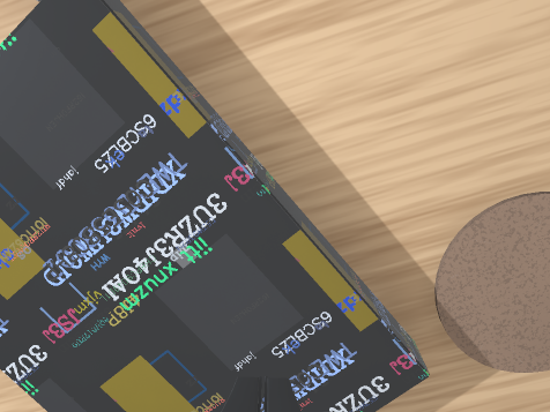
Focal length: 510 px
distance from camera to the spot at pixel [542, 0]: 23.6 centimeters
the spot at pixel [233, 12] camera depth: 23.9 centimeters
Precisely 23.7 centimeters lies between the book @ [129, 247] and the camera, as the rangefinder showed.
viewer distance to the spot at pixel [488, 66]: 24.4 centimeters
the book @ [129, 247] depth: 23.7 centimeters
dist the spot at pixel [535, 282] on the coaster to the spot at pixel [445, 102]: 10.7 centimeters
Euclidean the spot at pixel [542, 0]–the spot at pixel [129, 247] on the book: 22.1 centimeters
